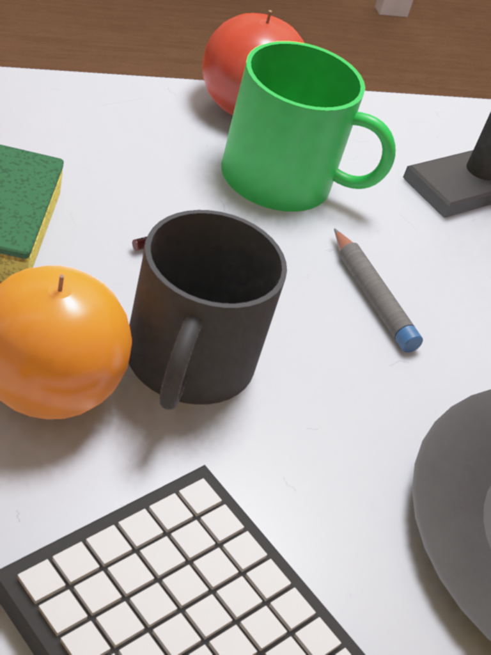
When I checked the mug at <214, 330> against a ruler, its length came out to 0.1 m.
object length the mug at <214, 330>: 0.1 m.
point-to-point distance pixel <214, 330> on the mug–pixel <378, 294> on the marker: 0.15 m.
